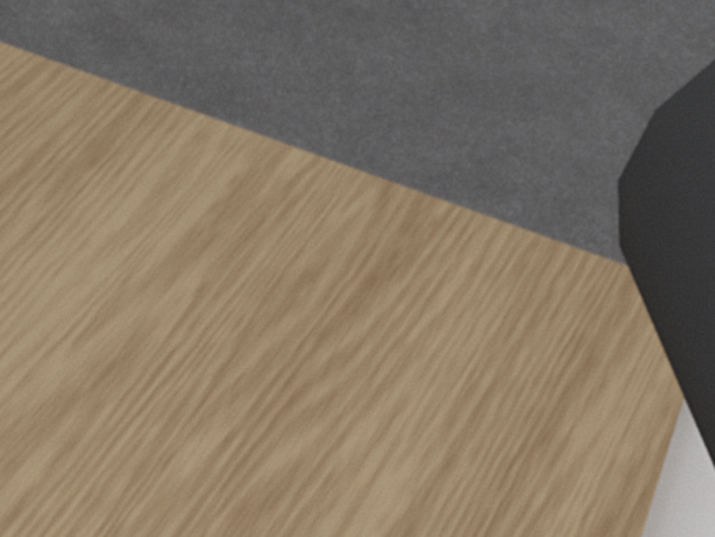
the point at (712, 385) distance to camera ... 0.29m
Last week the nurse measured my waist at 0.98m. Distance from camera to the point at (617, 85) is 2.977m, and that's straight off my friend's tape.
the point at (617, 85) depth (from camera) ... 2.977m
